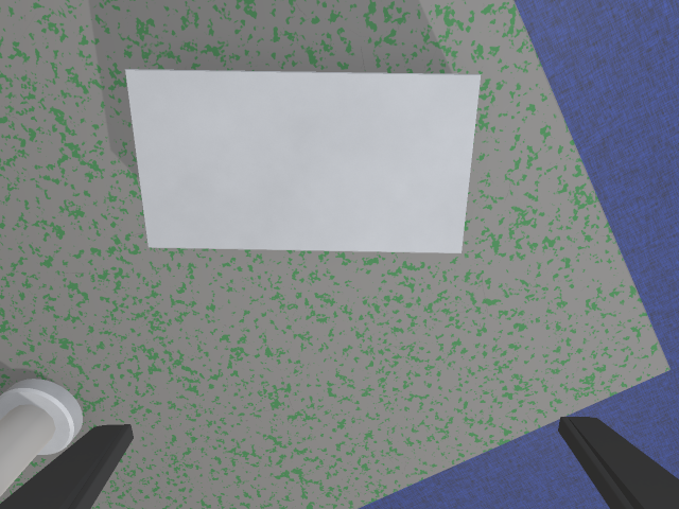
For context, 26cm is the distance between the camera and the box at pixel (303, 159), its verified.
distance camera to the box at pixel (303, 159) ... 26cm.
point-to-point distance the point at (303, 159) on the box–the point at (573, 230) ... 21cm.
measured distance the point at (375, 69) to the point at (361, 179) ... 9cm.
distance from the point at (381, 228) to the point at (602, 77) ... 75cm.
